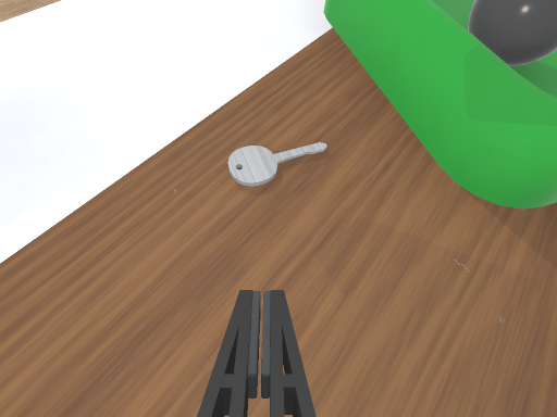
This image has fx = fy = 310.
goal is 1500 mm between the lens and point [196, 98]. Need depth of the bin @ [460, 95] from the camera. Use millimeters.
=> about 157 mm
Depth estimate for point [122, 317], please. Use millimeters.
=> about 127 mm
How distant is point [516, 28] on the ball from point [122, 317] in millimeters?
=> about 277 mm
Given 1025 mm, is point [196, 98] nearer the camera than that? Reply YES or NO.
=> YES
